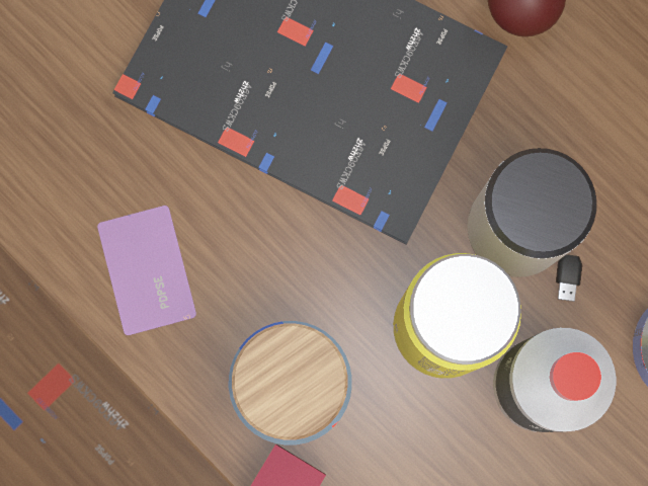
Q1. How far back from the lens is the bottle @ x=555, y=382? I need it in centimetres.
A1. 82.1 cm

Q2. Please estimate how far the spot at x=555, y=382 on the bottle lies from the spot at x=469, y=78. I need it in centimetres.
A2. 26.6 cm

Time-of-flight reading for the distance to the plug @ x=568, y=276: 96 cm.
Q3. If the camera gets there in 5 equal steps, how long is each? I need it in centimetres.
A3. 19.2 cm

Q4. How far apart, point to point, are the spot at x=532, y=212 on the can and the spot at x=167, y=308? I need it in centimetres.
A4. 27.7 cm

